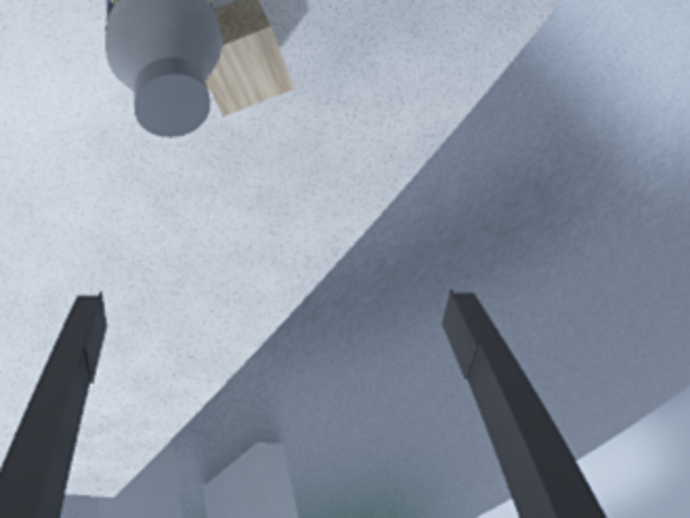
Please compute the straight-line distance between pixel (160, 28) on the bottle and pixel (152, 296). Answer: 14.2 inches.
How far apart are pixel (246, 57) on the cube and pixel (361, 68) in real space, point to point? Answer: 4.4 inches.
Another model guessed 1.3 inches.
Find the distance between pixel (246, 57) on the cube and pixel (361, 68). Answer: 4.4 inches.
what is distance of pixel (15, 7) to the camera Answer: 11.9 inches.
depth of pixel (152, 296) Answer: 21.4 inches.
